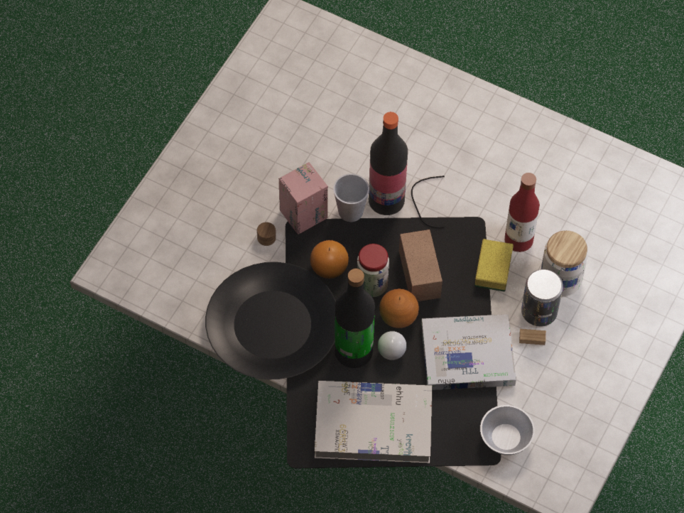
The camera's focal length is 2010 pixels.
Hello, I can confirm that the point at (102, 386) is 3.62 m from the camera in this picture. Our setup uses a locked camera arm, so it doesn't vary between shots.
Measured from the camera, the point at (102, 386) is 3.62 m away.
